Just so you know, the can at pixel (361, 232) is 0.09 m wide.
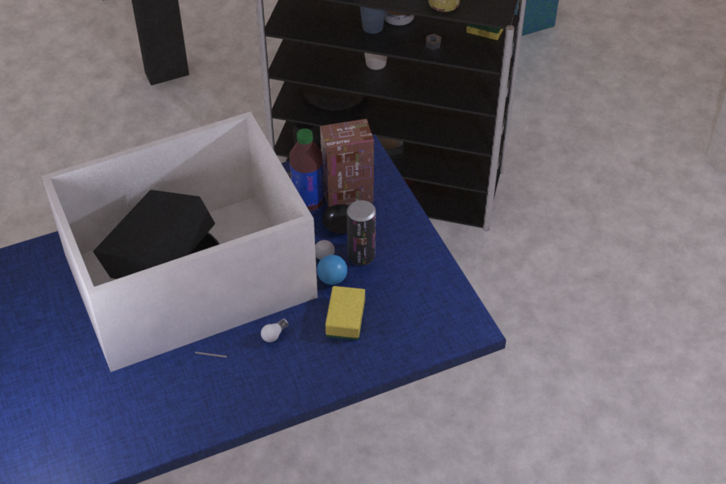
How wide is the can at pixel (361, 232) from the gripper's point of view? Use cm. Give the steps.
Actual size = 9.0 cm, as given
No estimate is needed, so the answer is 9.0 cm.
